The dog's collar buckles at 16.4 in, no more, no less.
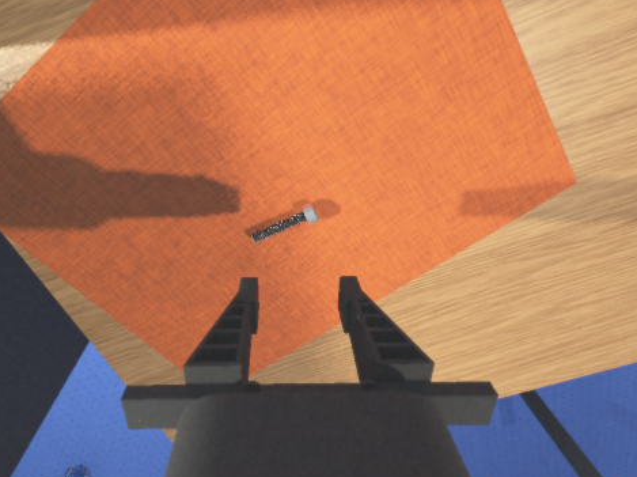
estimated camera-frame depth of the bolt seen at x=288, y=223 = 10 in
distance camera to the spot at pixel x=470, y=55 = 8.9 in
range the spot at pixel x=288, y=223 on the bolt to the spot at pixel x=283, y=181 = 1.2 in
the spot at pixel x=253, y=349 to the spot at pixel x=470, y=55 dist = 11 in
